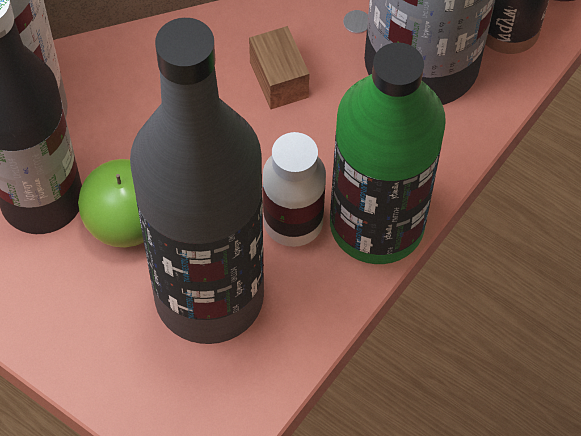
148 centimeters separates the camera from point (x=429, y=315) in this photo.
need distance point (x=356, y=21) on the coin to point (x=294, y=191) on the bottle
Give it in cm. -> 16.6 centimeters
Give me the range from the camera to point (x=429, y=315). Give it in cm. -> 148 centimeters
